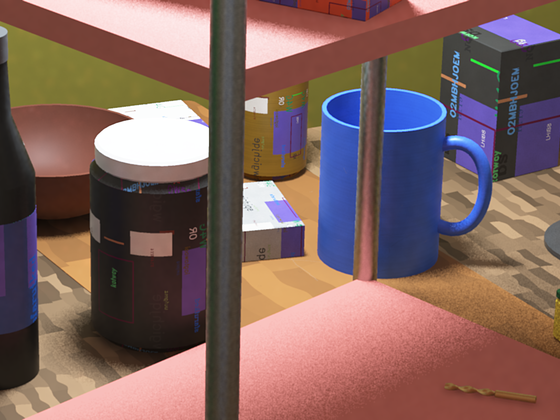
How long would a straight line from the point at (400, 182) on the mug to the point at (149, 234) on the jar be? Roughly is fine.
About 21 cm.

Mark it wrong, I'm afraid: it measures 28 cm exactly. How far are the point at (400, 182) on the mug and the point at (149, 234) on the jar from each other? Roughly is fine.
28 cm.

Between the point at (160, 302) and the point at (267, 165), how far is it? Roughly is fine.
About 41 cm.

